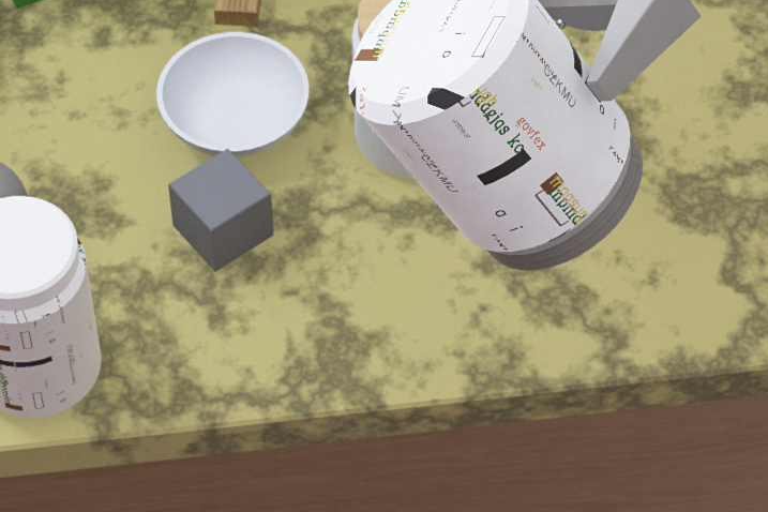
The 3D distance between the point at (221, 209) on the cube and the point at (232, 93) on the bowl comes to 113mm.
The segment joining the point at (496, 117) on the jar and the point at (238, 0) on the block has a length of 507mm.
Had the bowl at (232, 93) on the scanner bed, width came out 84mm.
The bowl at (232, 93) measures 84mm across.
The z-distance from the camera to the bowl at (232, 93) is 1571mm.
